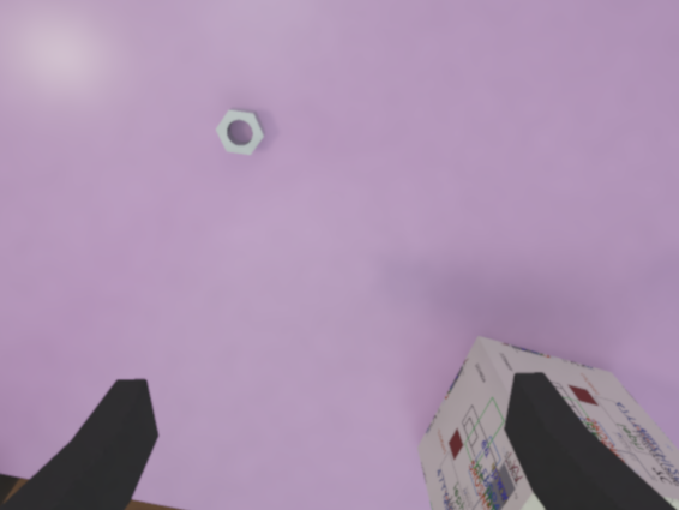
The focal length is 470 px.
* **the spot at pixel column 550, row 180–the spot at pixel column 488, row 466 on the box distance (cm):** 14.9
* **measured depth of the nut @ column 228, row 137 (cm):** 21.8
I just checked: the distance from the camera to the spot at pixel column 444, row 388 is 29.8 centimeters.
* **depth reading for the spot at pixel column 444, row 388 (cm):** 29.8
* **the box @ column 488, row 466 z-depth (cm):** 23.5
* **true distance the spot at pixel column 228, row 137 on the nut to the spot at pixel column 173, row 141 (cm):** 3
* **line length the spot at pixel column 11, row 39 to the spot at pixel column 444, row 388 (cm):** 29.4
